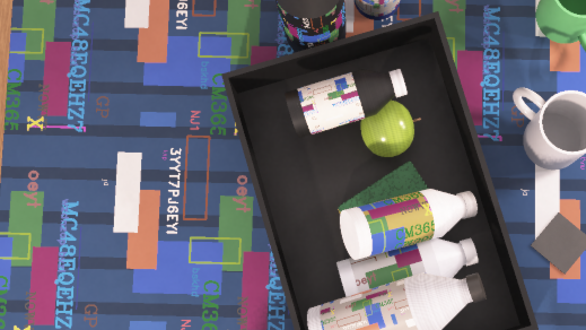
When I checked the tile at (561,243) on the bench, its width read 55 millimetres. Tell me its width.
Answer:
55 millimetres.
